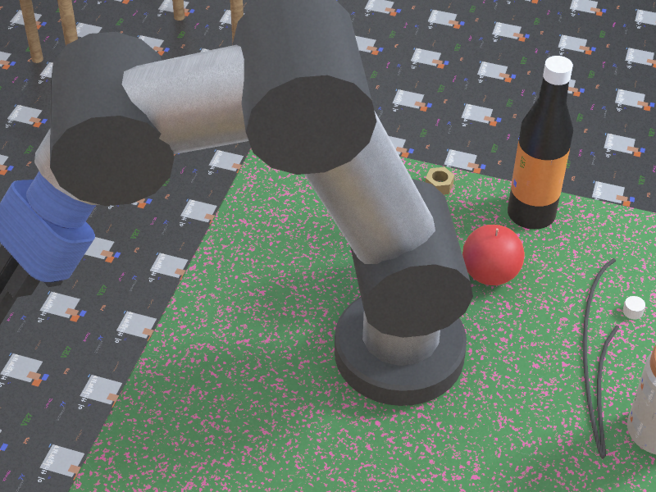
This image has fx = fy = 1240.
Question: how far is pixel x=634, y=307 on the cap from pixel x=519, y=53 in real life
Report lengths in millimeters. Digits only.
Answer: 1788

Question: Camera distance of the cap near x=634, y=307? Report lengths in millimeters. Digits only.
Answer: 1409

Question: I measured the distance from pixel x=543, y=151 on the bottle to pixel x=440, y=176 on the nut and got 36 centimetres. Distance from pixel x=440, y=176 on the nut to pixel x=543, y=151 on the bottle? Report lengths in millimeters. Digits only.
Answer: 360

